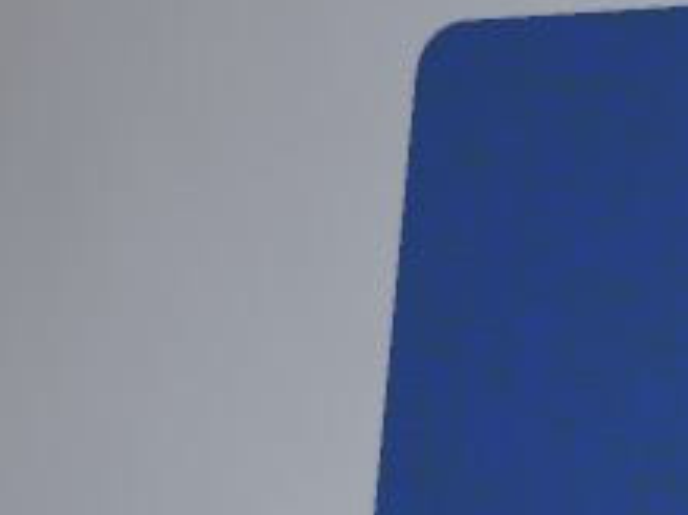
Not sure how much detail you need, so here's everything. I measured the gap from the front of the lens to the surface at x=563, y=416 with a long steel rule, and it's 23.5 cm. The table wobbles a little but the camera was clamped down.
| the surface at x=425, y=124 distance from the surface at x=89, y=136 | 9.5 cm |
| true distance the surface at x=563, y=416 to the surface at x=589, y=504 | 1.7 cm |
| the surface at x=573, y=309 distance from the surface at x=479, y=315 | 2.1 cm |
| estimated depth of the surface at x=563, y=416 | 23.5 cm |
